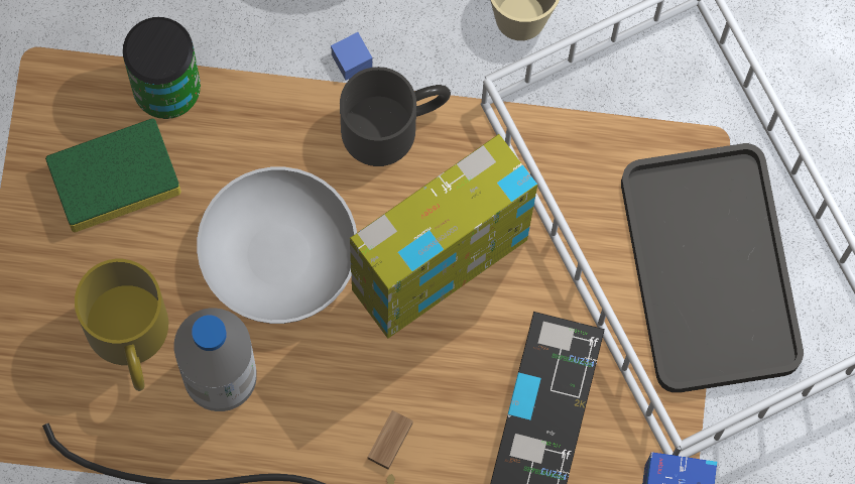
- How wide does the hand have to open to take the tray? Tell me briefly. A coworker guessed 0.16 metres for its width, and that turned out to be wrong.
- Roughly 0.14 metres.
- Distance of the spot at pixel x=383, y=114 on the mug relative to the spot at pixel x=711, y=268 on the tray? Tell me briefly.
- About 0.35 metres, straight-line.
